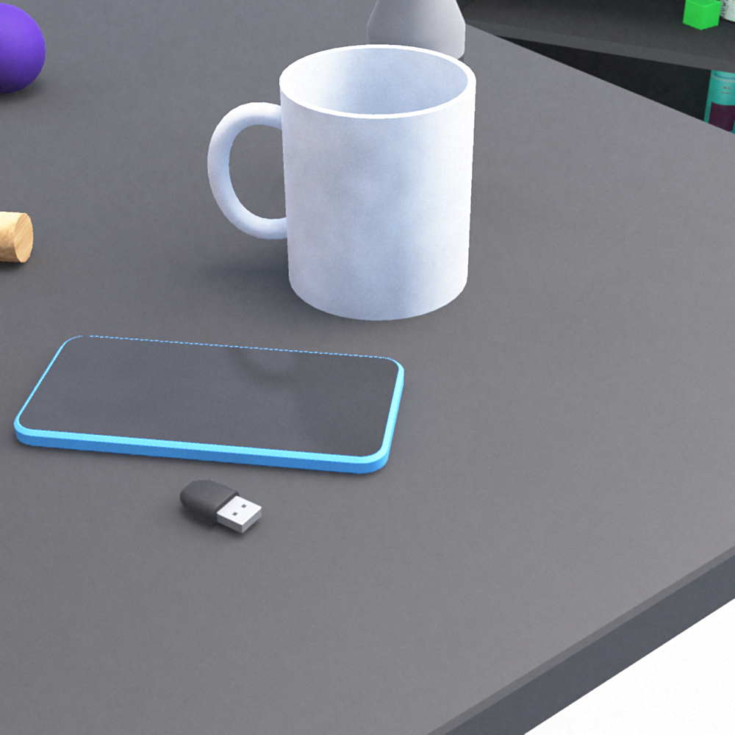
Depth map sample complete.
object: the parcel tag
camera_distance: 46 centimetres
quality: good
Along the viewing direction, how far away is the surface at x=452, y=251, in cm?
The depth is 59.2 centimetres.

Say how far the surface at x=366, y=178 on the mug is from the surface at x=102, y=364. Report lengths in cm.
It's about 14.1 centimetres.

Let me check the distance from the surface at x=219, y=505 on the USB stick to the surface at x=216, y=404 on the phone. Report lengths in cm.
I'd say 6.6 centimetres.

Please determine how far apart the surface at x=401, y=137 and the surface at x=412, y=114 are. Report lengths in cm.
It comes to 1.1 centimetres.

